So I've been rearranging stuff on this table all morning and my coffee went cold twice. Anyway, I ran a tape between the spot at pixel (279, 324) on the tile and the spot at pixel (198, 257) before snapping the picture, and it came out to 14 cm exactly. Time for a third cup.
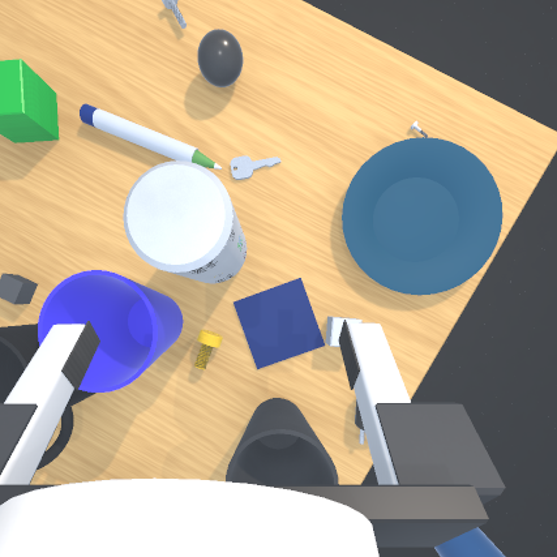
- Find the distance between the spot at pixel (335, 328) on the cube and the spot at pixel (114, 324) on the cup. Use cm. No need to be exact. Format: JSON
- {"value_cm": 20}
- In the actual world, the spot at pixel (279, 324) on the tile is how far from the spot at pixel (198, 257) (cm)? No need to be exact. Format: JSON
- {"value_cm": 14}
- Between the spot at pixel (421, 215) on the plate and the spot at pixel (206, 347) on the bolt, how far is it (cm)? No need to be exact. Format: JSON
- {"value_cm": 24}
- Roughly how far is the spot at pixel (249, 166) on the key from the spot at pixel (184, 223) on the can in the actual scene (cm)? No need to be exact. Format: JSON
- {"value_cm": 15}
